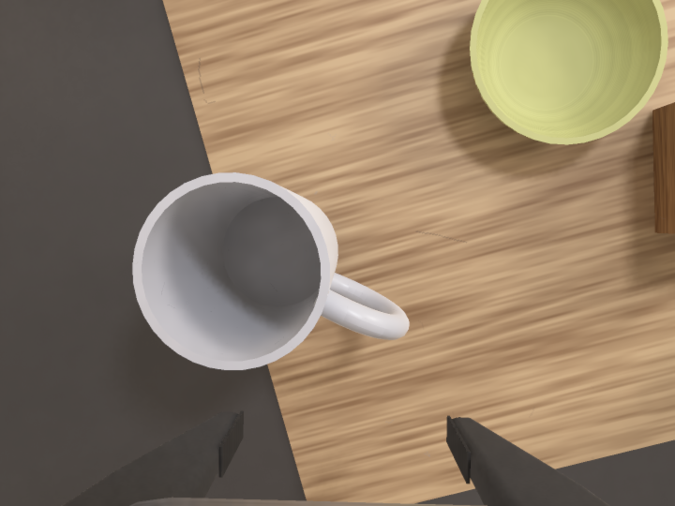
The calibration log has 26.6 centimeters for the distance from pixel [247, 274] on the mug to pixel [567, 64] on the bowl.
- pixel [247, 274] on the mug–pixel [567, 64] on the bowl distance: 26.6 centimeters
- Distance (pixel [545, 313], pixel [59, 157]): 37.1 centimeters
